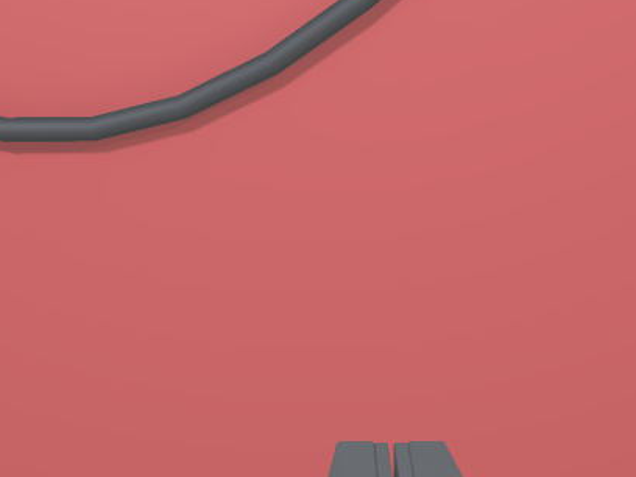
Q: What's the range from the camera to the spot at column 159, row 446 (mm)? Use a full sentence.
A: Along the camera's viewing axis, the spot at column 159, row 446 is 223 mm out.
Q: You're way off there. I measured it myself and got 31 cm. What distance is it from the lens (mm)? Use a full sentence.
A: The spot at column 159, row 446 is at a depth of 310 mm.
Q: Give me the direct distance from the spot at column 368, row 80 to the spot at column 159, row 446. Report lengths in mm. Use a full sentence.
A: Measured in 3D, the distance from the spot at column 368, row 80 to the spot at column 159, row 446 is 142 mm.
